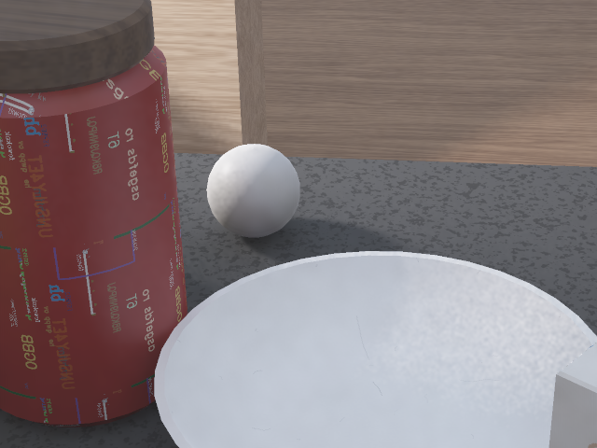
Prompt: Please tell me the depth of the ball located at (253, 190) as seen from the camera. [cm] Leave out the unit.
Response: 45.6

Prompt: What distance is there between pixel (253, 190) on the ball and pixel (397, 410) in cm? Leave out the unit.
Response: 12.1

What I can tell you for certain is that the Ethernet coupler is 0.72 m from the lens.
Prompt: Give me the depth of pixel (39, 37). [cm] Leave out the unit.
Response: 31.3

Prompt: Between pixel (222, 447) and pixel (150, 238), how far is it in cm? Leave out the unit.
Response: 6.5

